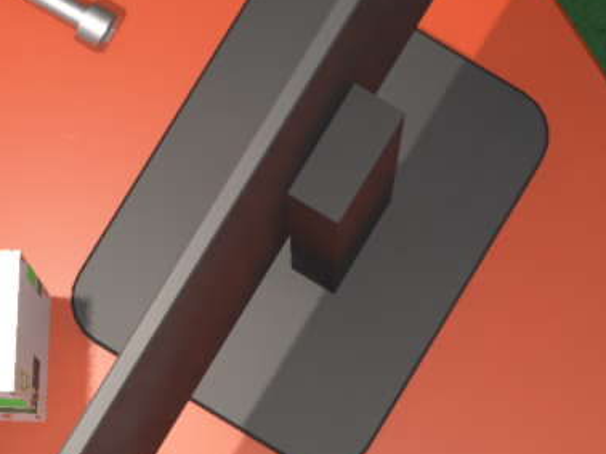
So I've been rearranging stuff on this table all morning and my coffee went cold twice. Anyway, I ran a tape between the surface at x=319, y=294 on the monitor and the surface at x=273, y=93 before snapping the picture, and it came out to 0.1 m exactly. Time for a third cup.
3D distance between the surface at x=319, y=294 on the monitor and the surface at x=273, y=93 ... 0.1 m
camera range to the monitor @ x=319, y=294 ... 1.7 m
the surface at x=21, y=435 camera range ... 1.7 m
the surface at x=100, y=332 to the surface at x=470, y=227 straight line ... 0.2 m
